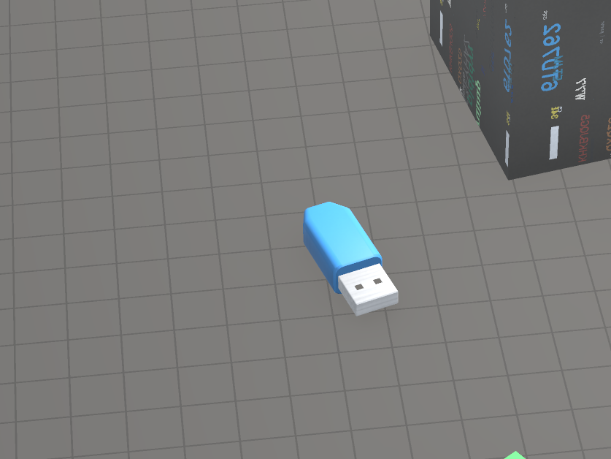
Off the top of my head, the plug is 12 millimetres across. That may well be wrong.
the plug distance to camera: 617 millimetres.
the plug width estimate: 15 millimetres.
